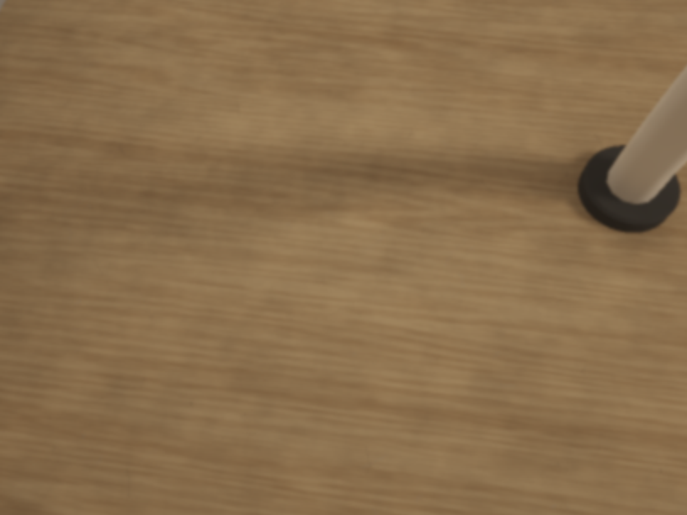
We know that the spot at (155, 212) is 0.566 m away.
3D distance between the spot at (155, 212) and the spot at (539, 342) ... 0.387 m
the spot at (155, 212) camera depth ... 0.566 m
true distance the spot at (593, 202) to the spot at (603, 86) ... 0.163 m
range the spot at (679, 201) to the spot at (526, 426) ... 0.274 m
